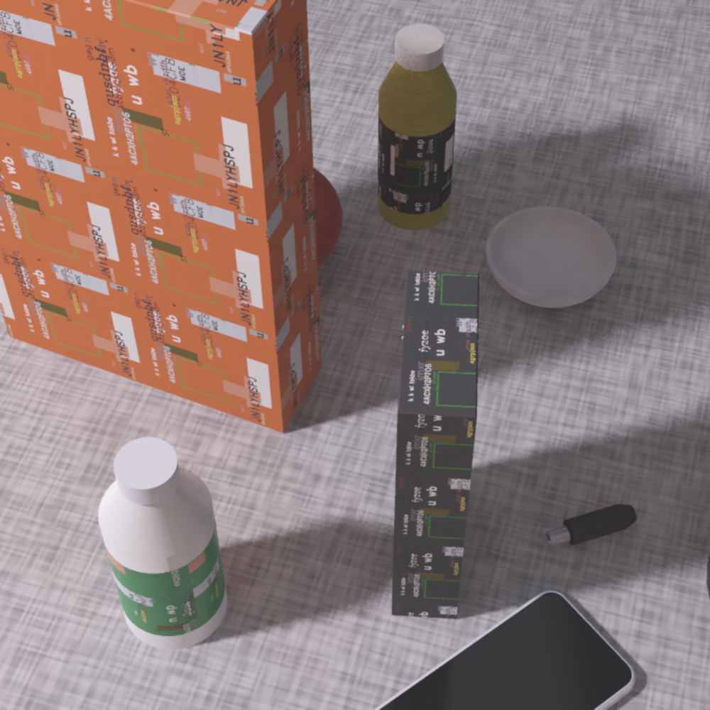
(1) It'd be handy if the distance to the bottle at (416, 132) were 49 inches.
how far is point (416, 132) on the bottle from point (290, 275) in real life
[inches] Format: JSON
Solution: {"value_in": 6.7}
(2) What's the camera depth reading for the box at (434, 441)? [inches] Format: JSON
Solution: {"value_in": 24.2}
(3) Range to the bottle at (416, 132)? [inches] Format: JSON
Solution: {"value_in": 33.9}
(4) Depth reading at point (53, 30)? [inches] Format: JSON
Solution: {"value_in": 25.3}
